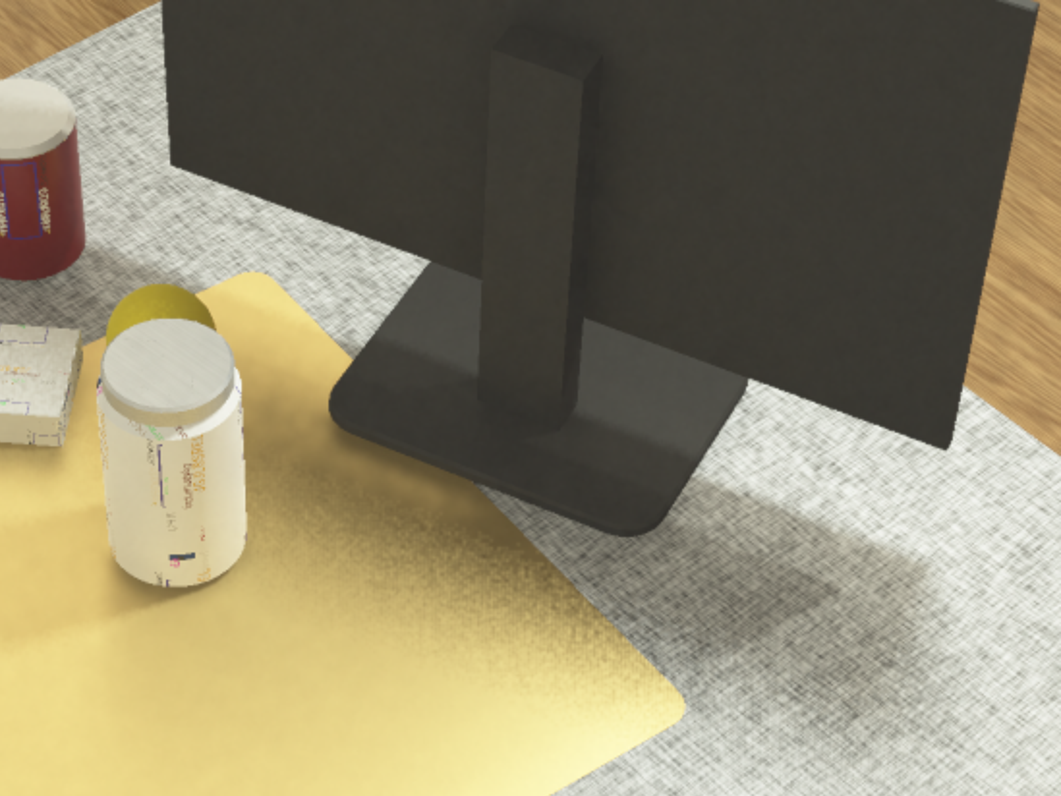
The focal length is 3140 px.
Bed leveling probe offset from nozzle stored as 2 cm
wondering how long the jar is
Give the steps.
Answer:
Depth ≈ 176.0 cm
Opposite edges: (165, 319), (178, 585)
Size in the image = √((178 − 165)² + (585 − 319)²) = 266 px
True size = depth × size in the image / focal length = 176.0 × 266 / 3140 = 14.9 cm
